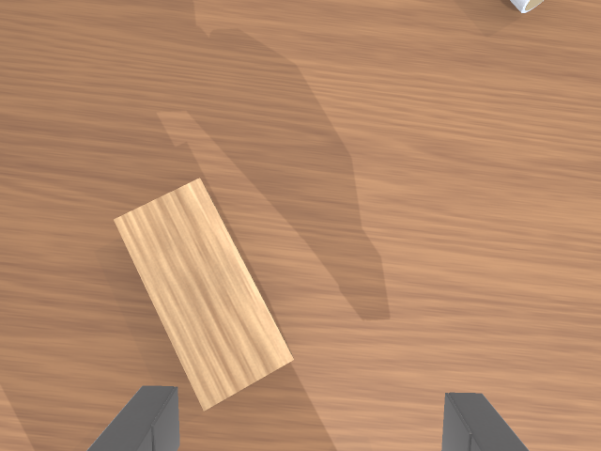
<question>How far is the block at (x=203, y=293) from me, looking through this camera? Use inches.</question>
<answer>5.3</answer>
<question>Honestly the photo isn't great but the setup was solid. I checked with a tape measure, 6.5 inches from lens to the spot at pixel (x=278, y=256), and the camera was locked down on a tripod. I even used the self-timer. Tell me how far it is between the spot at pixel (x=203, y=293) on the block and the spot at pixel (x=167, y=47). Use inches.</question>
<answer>4.4</answer>
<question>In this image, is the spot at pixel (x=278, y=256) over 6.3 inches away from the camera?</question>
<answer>yes</answer>
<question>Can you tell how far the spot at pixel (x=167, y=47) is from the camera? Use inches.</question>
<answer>7.1</answer>
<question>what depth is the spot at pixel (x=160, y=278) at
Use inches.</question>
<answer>5.6</answer>
